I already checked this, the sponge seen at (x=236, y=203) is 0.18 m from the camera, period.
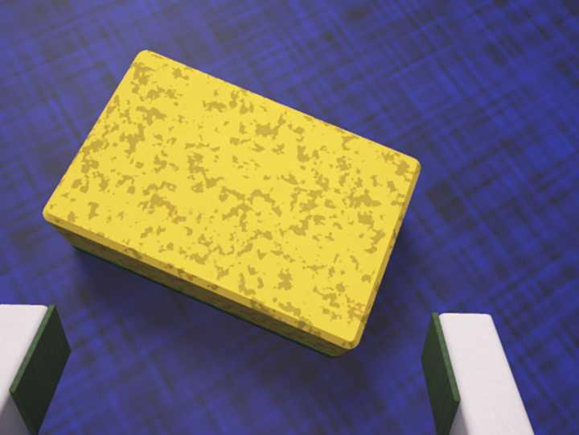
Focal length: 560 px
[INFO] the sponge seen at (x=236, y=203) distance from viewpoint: 0.18 m
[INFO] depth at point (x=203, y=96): 0.19 m
